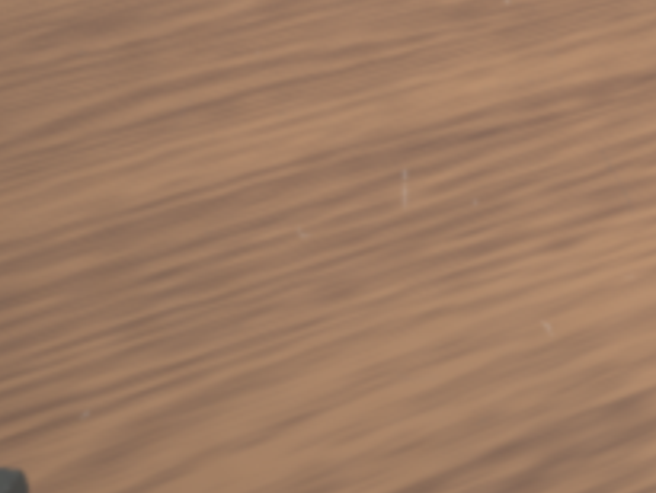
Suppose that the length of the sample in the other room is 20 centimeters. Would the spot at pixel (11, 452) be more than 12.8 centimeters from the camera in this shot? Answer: Yes.
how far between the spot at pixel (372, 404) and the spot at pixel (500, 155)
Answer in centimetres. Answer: About 7.2 centimeters apart.
